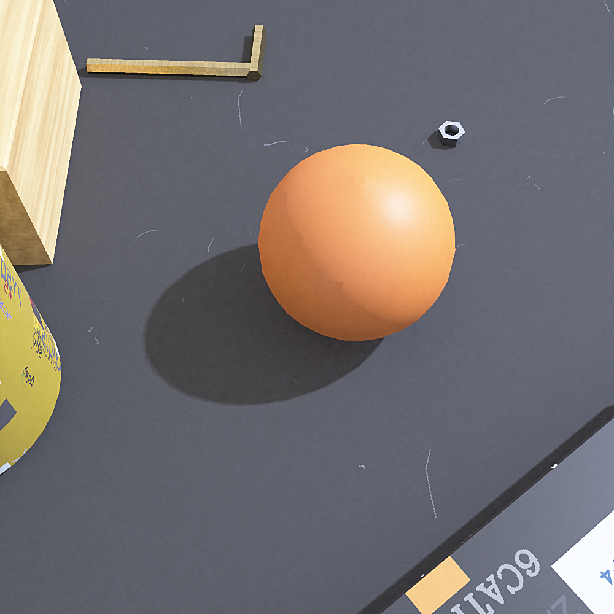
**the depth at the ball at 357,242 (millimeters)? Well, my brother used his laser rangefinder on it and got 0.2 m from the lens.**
200 millimeters

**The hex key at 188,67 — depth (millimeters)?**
294 millimeters

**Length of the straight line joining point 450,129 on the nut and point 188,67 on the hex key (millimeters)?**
94 millimeters

